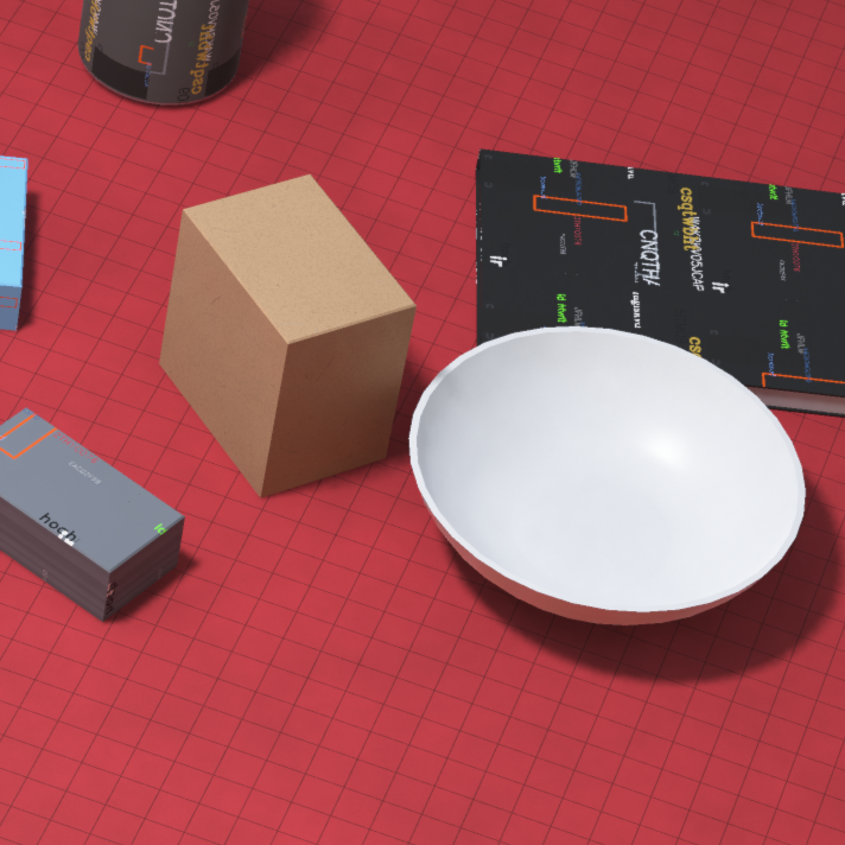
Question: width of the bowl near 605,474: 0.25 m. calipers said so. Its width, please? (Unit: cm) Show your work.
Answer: Actual size ≈ 25.0 cm (your figure)
Answer: 25.0 cm
